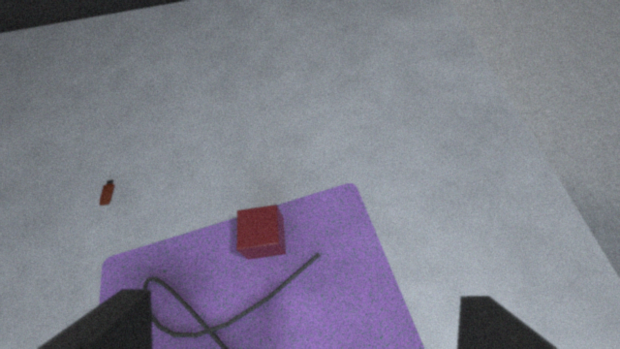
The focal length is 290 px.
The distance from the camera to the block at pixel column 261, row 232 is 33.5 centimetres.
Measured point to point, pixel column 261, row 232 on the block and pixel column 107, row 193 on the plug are 26.6 centimetres apart.
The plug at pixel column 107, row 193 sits 43.5 centimetres from the camera.
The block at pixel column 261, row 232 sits 33.5 centimetres from the camera.
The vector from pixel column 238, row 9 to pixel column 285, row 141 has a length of 37.8 centimetres.
